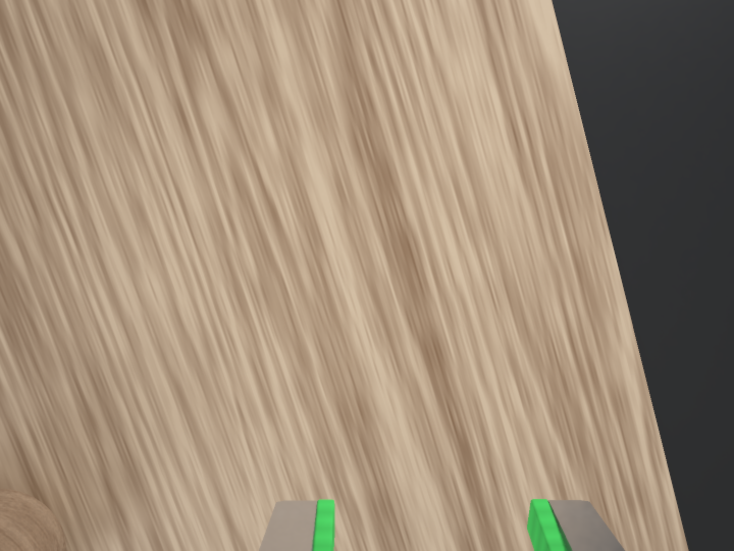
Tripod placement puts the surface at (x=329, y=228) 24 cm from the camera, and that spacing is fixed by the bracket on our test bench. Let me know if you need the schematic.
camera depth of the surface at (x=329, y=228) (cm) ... 24
